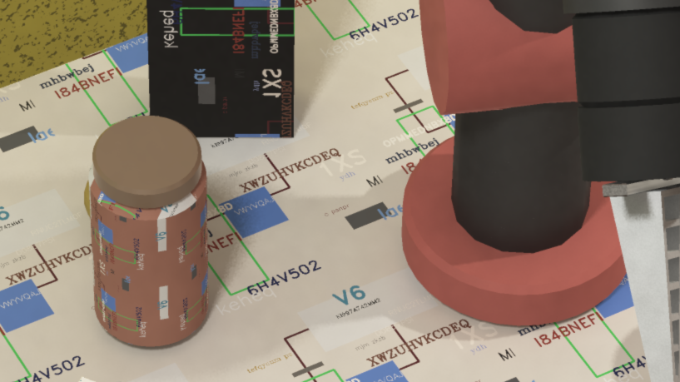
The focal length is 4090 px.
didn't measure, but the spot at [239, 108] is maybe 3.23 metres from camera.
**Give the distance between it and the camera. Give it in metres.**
Approximately 2.47 metres.

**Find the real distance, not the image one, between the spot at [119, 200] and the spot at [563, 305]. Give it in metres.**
roughly 0.28 metres

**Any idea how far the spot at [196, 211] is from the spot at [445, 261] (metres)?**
Just about 0.16 metres.

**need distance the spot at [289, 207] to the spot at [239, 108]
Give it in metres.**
My estimate is 0.07 metres.

